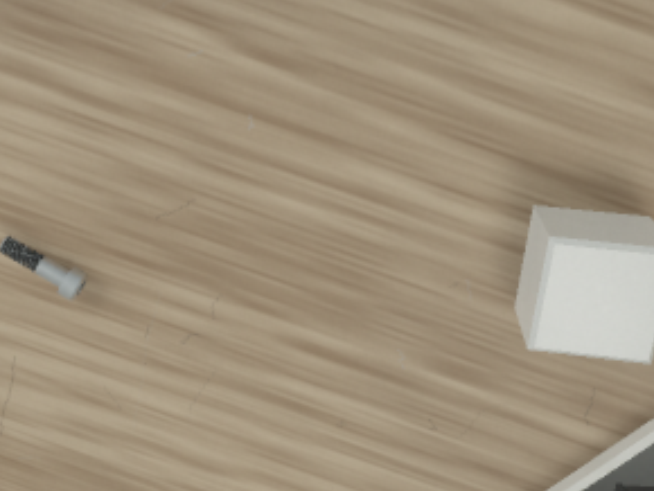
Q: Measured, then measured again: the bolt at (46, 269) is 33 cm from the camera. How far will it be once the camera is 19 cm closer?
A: 14 cm
